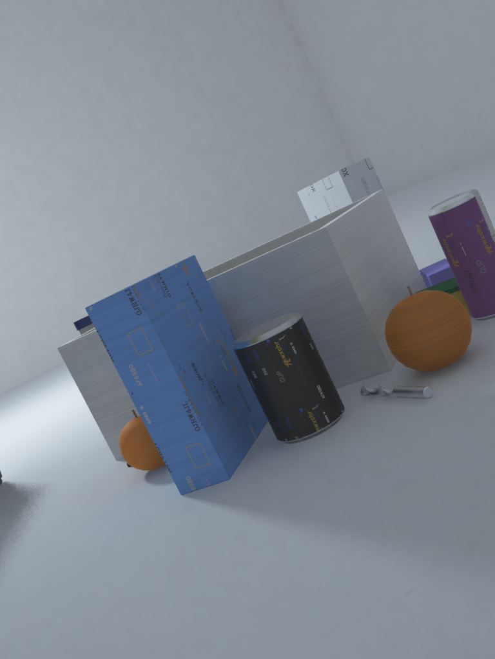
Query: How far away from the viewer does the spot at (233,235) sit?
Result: Approximately 391.1 centimetres.
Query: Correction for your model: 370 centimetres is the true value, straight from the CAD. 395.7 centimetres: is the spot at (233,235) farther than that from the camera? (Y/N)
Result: N.
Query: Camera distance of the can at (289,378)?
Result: Approximately 61.6 centimetres.
